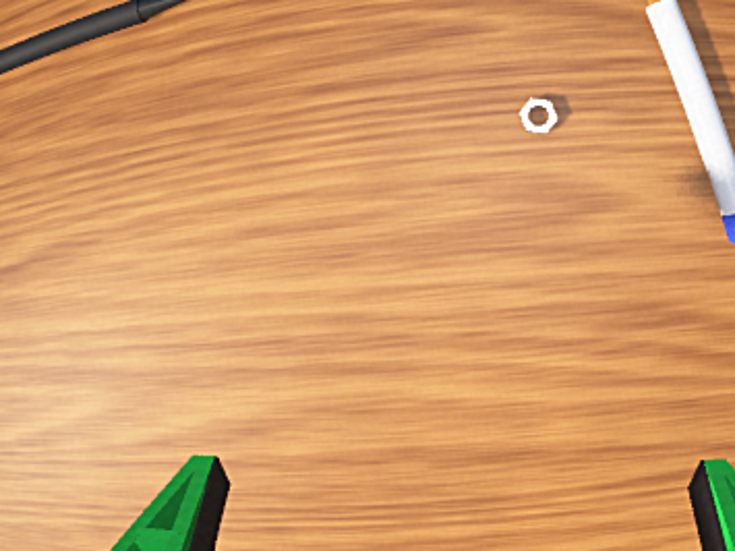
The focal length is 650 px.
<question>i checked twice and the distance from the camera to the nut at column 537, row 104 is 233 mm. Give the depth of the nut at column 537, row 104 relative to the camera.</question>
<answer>233 mm.</answer>
